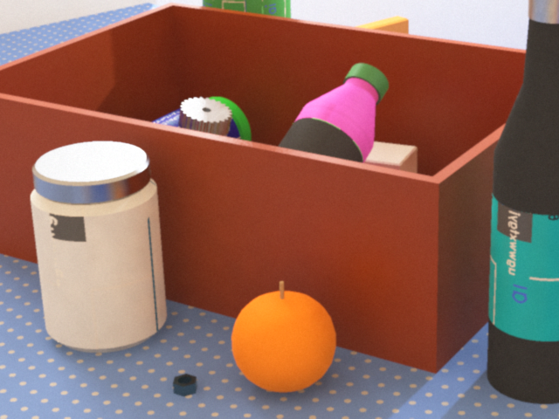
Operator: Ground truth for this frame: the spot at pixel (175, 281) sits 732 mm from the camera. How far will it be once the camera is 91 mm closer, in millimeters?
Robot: That would be 641 mm.
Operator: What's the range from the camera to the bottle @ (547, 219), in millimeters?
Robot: 587 mm from the camera.
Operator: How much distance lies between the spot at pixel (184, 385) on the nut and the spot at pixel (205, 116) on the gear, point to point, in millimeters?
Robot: 248 mm
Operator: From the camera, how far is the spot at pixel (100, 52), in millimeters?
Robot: That's 885 mm.
